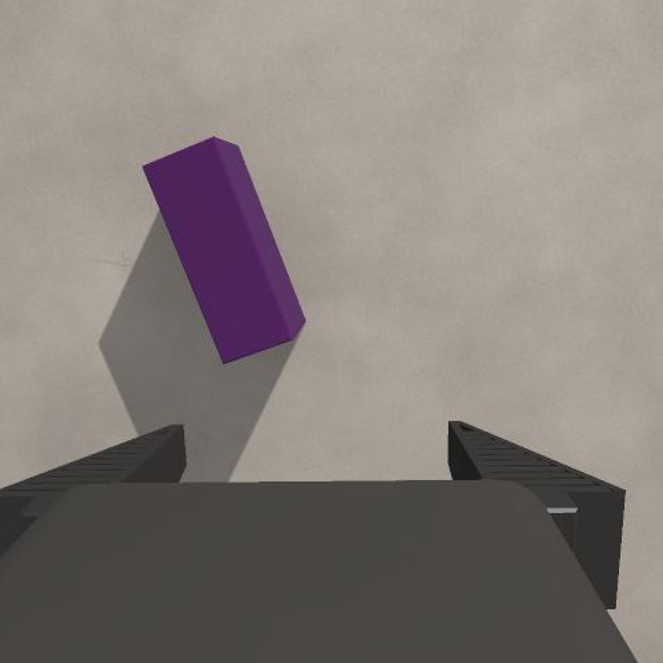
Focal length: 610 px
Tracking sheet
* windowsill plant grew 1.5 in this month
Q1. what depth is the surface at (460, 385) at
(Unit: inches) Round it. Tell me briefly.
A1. Depth: 8 in.

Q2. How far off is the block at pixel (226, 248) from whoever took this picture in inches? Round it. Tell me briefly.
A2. 7 in from the camera.

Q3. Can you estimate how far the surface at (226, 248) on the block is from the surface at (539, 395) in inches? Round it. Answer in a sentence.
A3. It's about 4 in.

